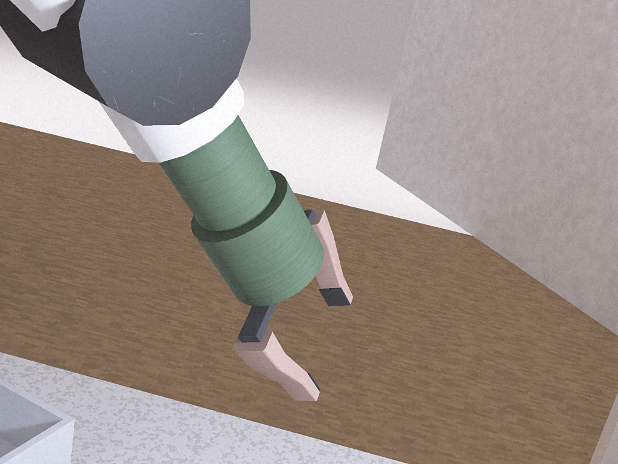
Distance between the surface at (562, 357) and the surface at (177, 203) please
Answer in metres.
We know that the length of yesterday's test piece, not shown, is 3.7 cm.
Roughly 2.338m.
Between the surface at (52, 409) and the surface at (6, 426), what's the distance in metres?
Roughly 0.082m.
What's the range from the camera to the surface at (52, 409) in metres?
Roughly 0.832m.
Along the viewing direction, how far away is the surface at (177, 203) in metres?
Roughly 4.454m.
